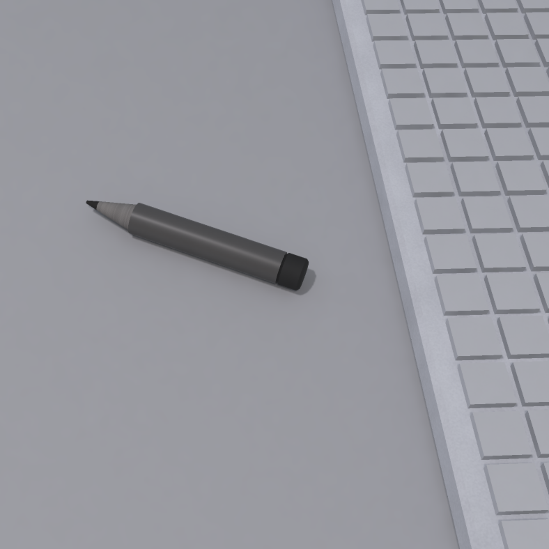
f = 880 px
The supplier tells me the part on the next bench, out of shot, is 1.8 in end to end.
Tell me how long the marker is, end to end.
3.7 in
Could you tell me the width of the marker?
0.5 in
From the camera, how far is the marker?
13.4 in
